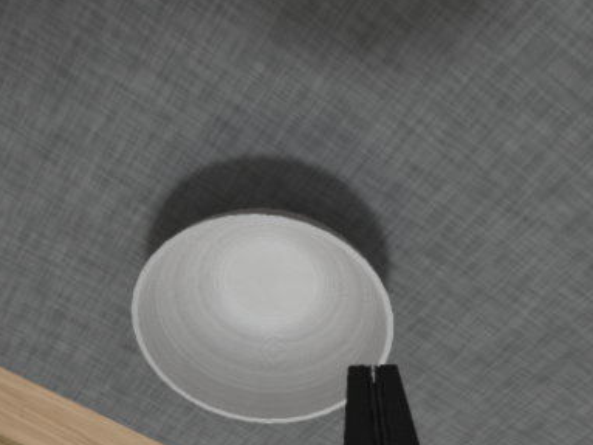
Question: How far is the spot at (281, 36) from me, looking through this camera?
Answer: 0.265 m

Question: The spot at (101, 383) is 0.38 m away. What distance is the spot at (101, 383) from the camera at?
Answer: 0.38 m

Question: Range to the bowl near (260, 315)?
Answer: 0.339 m

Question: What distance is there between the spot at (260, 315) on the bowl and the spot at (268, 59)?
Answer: 0.147 m

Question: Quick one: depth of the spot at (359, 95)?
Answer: 0.277 m

